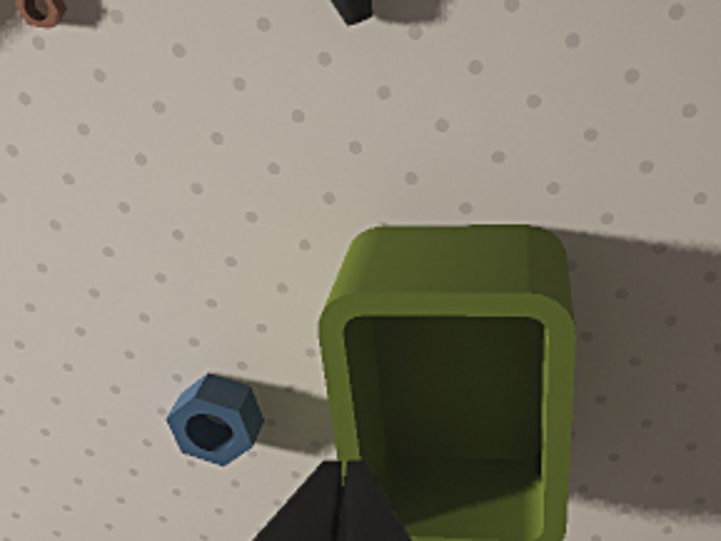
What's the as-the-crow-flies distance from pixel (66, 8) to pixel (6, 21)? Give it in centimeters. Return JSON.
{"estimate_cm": 1.8}
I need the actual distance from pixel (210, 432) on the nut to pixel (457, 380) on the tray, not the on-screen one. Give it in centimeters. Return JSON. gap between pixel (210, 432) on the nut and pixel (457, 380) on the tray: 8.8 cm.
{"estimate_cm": 8.8}
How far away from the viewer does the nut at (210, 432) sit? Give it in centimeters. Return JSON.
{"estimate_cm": 26.5}
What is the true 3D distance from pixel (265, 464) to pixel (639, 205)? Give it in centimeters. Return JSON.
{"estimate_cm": 15.6}
